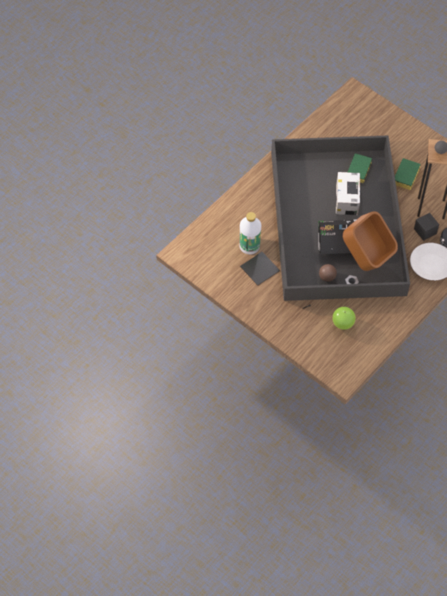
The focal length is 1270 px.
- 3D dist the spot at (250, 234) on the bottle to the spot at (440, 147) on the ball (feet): 2
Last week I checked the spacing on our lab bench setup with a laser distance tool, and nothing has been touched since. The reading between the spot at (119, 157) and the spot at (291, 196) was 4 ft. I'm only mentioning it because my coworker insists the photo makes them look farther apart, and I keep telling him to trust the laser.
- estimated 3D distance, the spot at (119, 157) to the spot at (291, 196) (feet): 4
